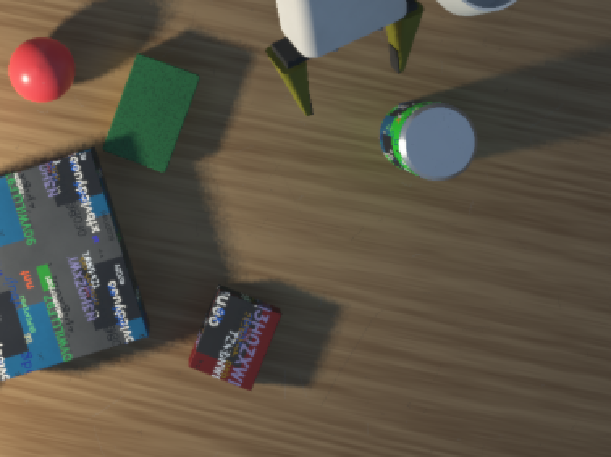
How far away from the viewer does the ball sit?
Approx. 1033 millimetres
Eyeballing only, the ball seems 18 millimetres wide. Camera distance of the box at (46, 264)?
Approx. 1052 millimetres
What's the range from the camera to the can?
Approx. 992 millimetres
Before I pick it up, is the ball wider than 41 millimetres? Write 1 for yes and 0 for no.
1
